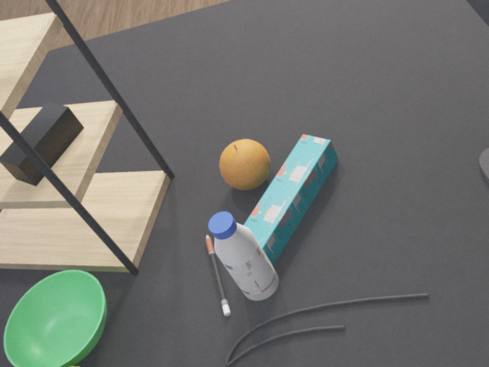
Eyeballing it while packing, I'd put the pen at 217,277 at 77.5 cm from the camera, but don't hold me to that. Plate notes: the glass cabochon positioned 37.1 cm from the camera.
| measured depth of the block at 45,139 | 90.4 cm. |
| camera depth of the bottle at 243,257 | 81.8 cm. |
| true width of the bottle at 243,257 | 4.8 cm. |
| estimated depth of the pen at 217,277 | 92.1 cm. |
